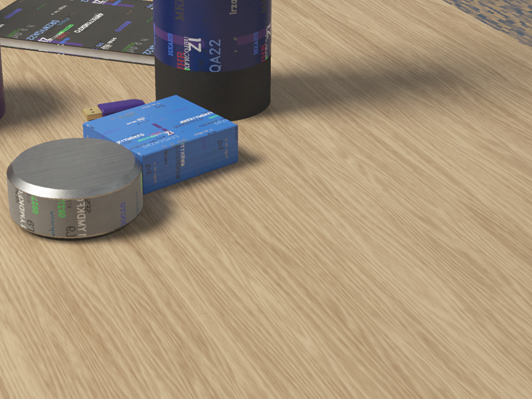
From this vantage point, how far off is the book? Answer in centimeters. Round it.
About 116 cm
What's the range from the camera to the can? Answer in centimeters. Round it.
About 81 cm
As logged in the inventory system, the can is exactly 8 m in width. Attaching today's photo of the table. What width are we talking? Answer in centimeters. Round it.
About 8 cm, going by the photo. Is 8 m a typo?
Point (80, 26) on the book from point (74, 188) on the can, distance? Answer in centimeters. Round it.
About 37 cm
